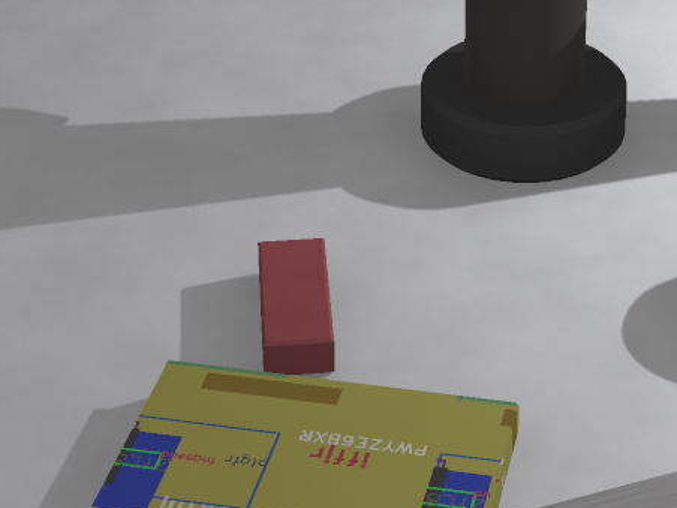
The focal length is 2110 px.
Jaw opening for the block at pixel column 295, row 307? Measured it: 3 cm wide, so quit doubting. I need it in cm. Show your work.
Actual size ≈ 3.0 cm (as stated)
No estimate is needed, so the answer is 3.0 cm.
